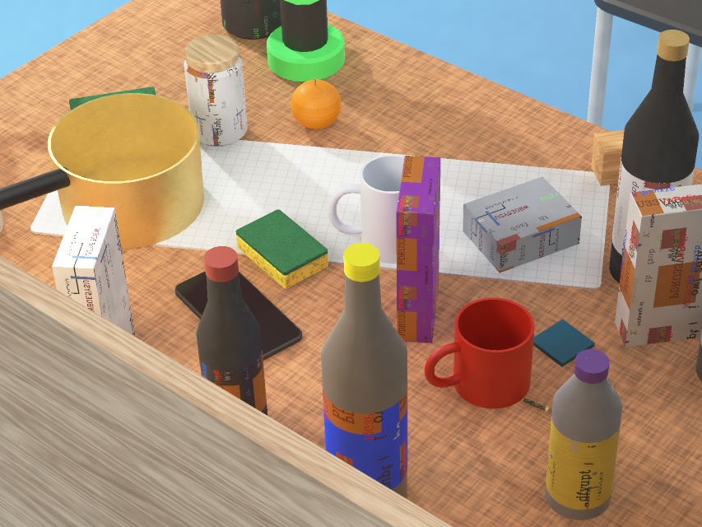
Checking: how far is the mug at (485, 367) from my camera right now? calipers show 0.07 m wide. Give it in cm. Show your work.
Real span ≈ 7.0 cm (your figure)
Endpoints: (454, 334), (531, 371)
Apparent span = √((531 − 454)² + (371 − 334)²) = 85 px
Focal length ≈ 1580 px
Distance from the camera = focal length × real span / apparent span = 1580 × 7.0 / 85 = 130.1 cm
